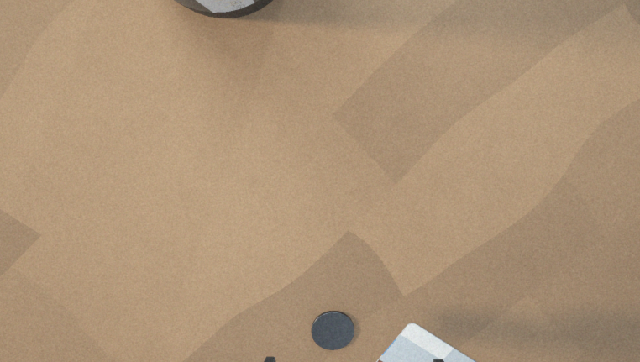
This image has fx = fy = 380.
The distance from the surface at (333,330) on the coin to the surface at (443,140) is 11 cm.
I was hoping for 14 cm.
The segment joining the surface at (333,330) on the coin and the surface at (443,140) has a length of 11 cm.
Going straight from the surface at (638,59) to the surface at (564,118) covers 4 cm.
